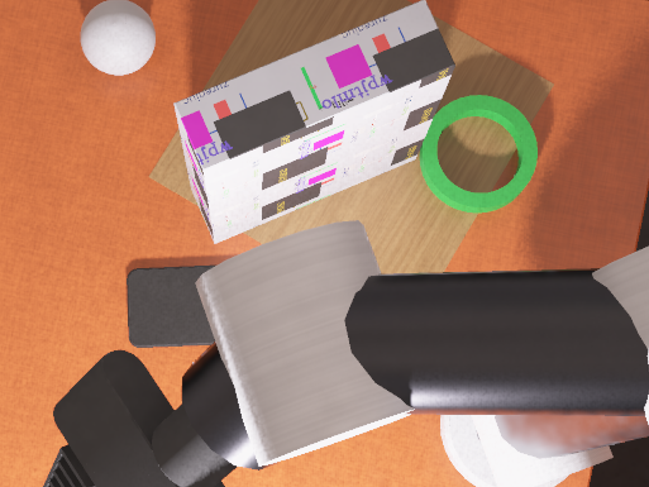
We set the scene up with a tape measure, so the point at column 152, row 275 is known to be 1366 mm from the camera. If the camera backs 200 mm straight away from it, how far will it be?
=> 1566 mm
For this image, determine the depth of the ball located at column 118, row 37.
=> About 1345 mm
